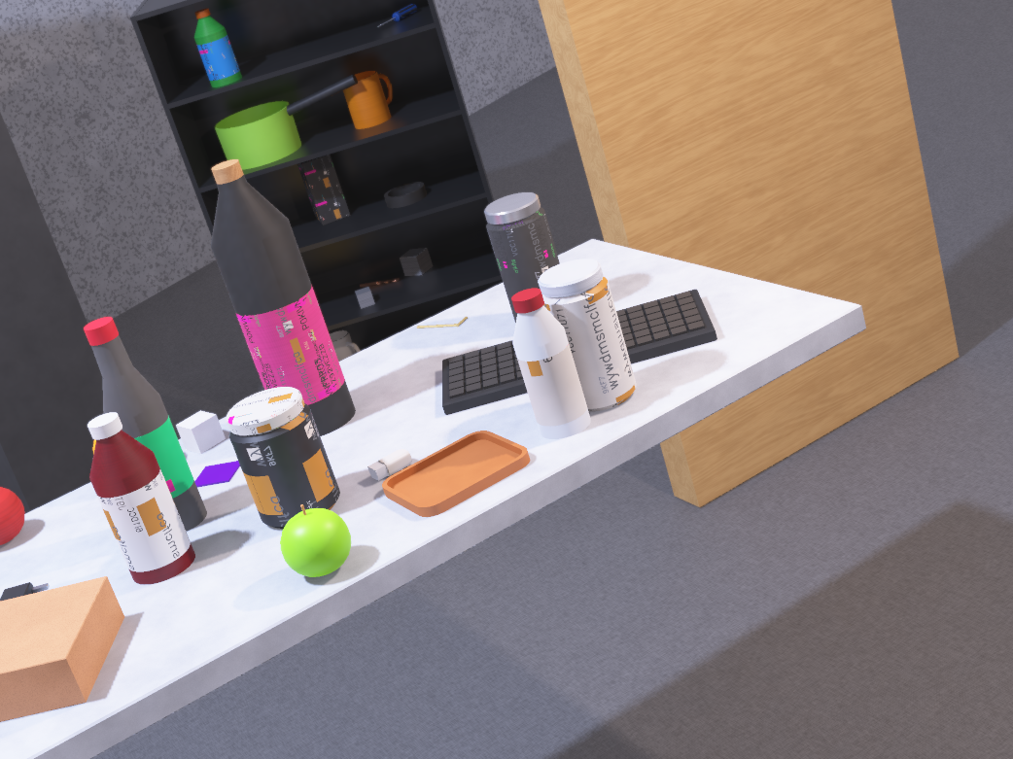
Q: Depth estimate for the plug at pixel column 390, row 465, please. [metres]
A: 1.64 metres
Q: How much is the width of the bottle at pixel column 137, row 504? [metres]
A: 0.06 metres
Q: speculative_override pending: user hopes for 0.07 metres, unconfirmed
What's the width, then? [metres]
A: 0.06 metres
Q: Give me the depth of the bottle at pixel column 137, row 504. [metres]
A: 1.55 metres
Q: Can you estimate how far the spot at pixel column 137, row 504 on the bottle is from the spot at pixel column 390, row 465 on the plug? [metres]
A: 0.26 metres
